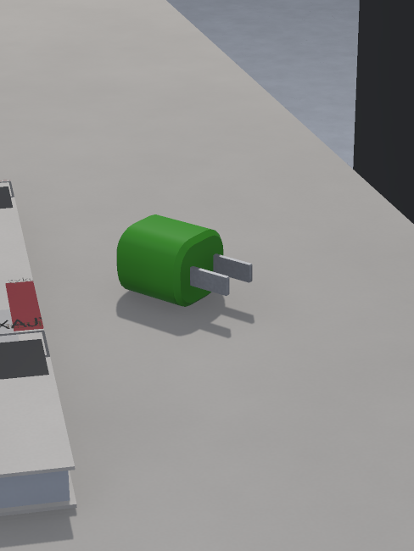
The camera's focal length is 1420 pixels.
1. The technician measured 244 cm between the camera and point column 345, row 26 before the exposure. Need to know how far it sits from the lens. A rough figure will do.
244 cm
